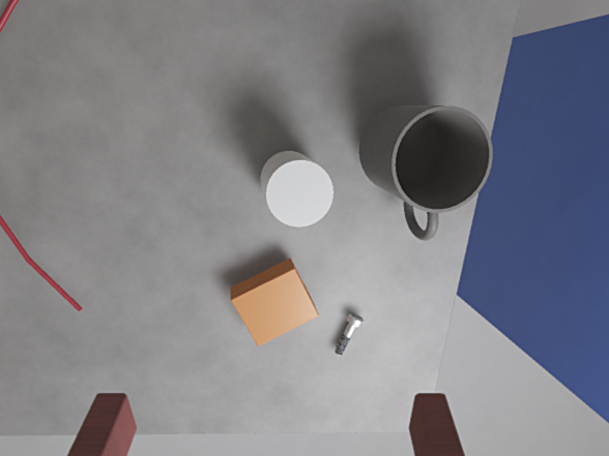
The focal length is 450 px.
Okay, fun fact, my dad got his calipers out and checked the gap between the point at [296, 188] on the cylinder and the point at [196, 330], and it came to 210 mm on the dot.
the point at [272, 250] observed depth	474 mm
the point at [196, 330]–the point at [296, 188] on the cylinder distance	210 mm
